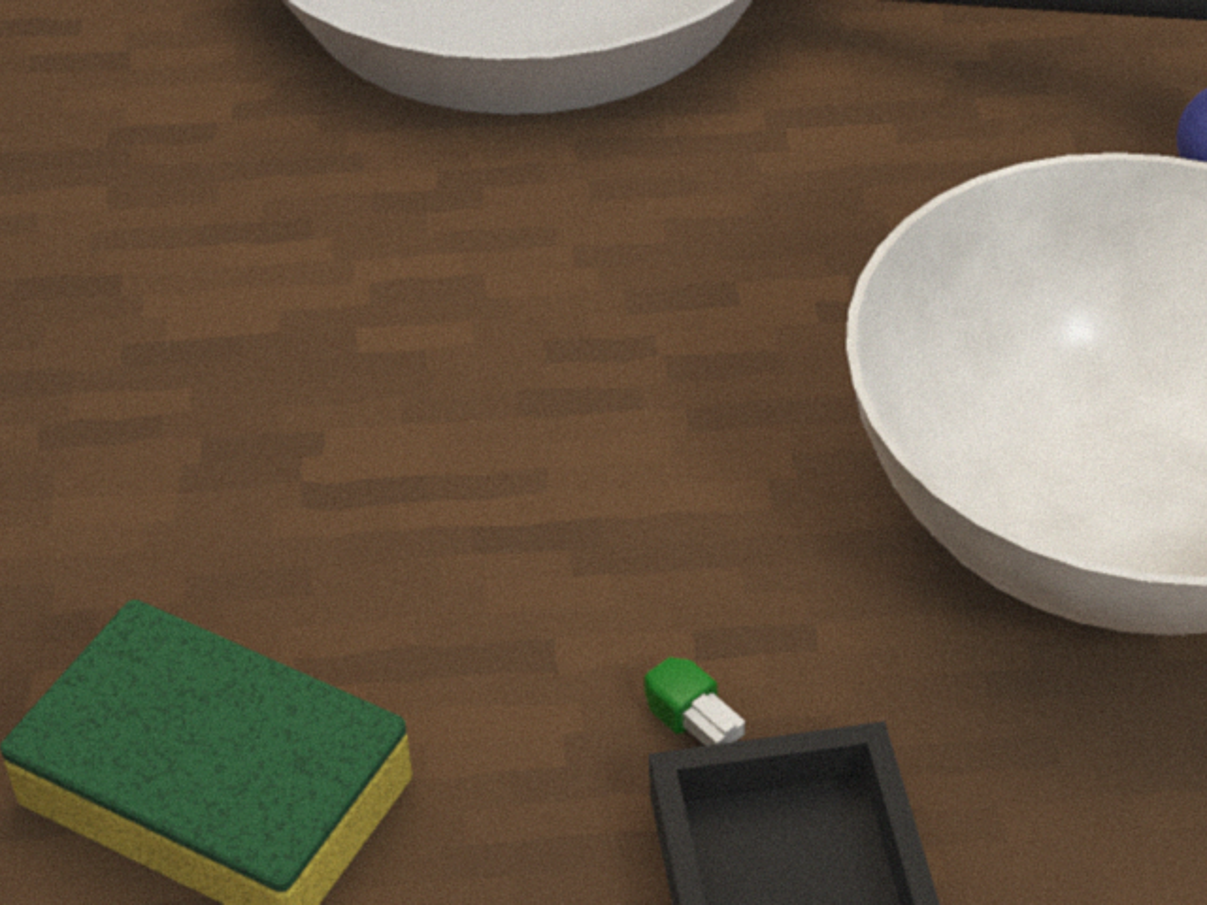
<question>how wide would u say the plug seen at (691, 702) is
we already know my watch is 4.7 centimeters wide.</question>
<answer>2 centimeters</answer>
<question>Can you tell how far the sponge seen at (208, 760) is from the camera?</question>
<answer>67.8 centimeters</answer>
